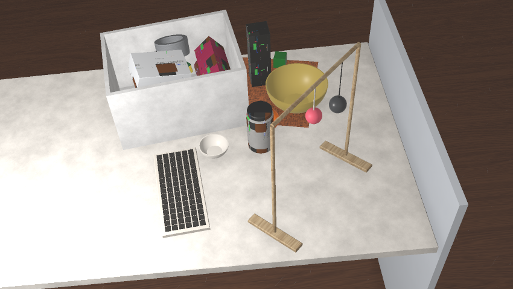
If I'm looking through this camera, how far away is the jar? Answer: Its depth is about 5.4 feet.
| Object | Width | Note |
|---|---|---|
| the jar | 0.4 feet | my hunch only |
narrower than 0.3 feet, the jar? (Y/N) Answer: Y.
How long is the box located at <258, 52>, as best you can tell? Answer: Somewhere around 0.7 feet.
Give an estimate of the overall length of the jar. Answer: Somewhere around 0.5 feet.
